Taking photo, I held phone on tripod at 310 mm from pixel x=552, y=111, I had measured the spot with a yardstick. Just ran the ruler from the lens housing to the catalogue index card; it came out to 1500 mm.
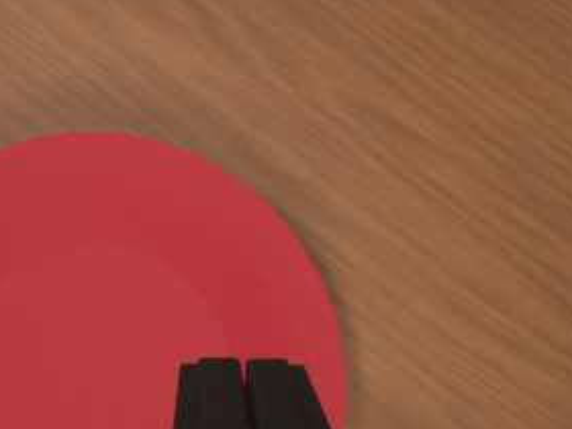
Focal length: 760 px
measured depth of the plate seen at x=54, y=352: 281 mm
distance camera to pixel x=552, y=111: 310 mm
